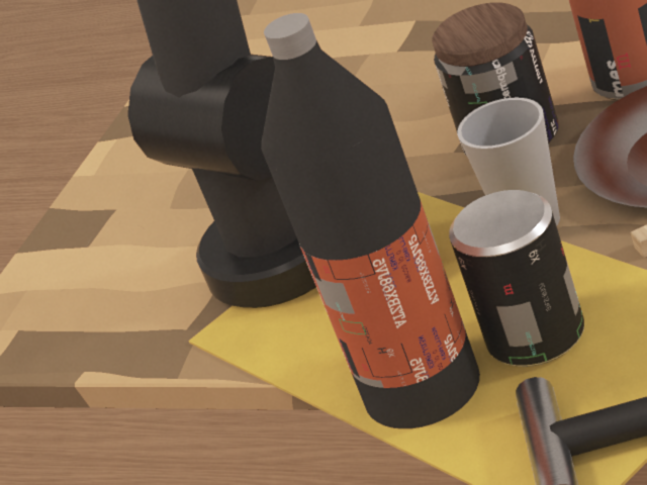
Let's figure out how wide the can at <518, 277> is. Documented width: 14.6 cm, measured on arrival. 14.6 cm wide.
